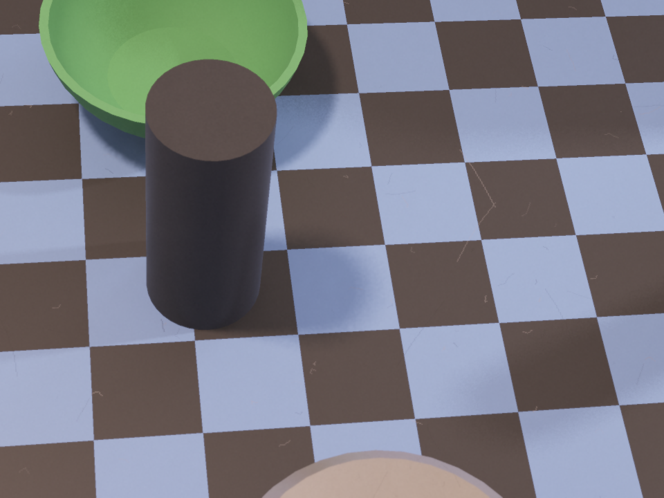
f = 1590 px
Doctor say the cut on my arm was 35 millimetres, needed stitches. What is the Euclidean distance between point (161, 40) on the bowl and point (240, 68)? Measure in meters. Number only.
0.12
